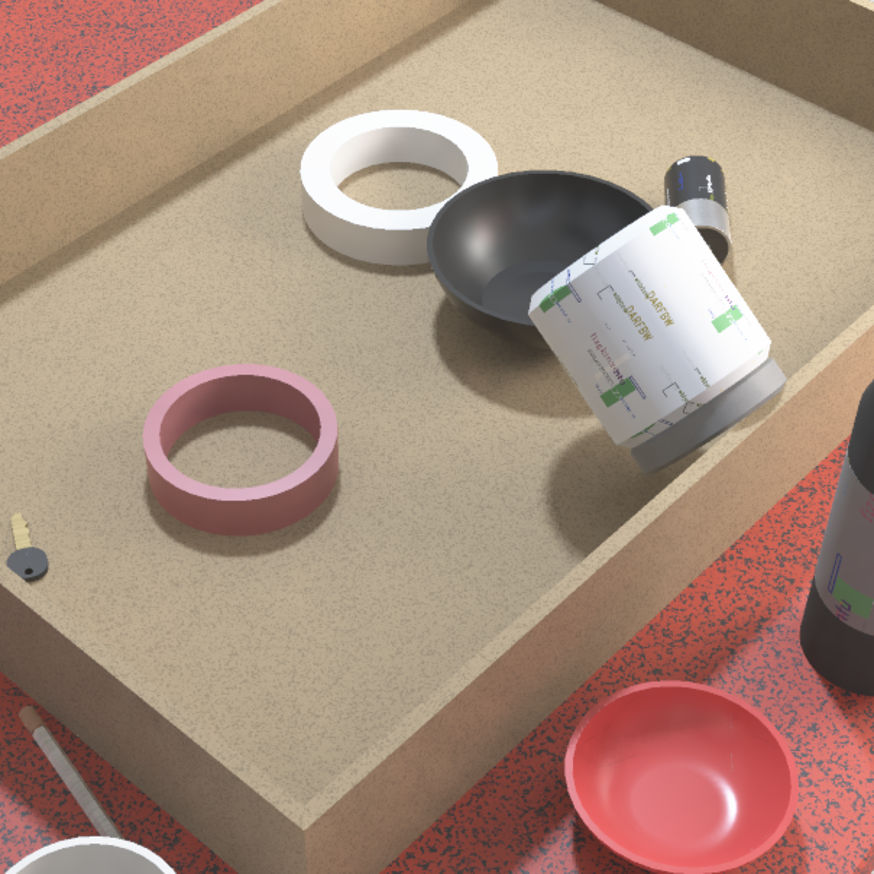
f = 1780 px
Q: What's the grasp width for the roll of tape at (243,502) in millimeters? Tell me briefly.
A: Just about 90 millimetres.
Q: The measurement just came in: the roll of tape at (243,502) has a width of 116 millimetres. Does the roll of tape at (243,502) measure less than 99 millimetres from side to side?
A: no
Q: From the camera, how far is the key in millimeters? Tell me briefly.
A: That's 1056 millimetres.
